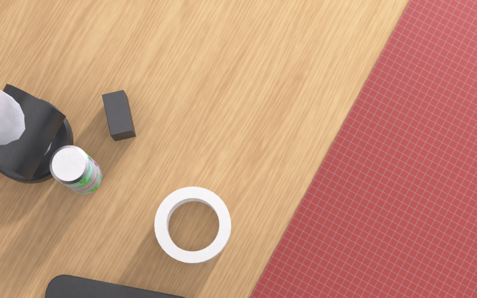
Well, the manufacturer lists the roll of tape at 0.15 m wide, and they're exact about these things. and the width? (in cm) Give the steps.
Physical size = 15.0 cm (from the question)
So the width is 15.0 cm.
